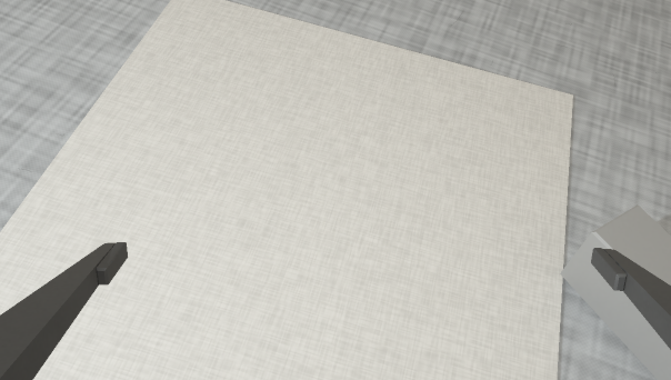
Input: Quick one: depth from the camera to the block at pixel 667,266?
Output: Approximately 32.9 centimeters.
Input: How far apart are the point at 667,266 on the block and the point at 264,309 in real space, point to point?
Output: About 21 centimeters.
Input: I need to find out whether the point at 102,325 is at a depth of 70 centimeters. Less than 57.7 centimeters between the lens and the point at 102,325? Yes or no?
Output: Yes.
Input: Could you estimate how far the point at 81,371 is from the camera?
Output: Looks like 30.8 centimeters.
